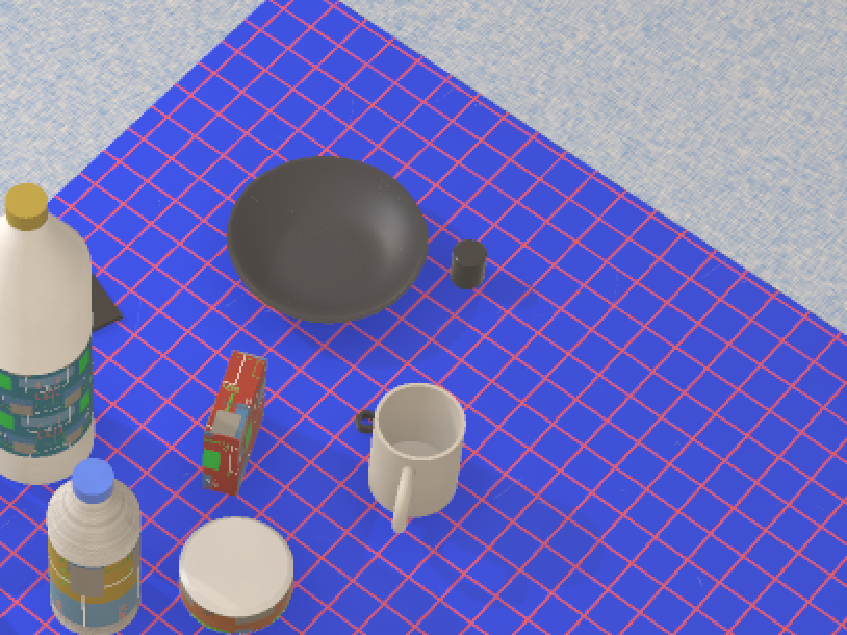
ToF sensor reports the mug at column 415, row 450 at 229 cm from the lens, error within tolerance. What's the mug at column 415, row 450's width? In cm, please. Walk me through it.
Depth ≈ 229.0 cm (your figure)
Opposite edges: (370, 453), (459, 463)
Size in pixels = √((459 − 370)² + (463 − 453)²) = 90 px
Focal length ≈ 3490 px
Physical size = depth × size in pixels ÷ focal length = 229.0 × 90 ÷ 3490 = 5.9 cm
